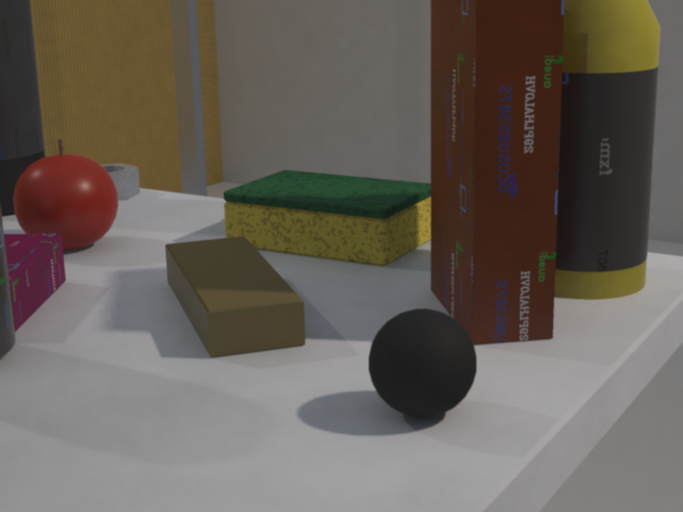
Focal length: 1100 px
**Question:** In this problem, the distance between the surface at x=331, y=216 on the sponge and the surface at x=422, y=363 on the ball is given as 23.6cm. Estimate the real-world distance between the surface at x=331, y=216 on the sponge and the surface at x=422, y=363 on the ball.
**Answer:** 23.6cm

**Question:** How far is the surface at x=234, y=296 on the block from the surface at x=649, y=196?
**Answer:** 22.2cm

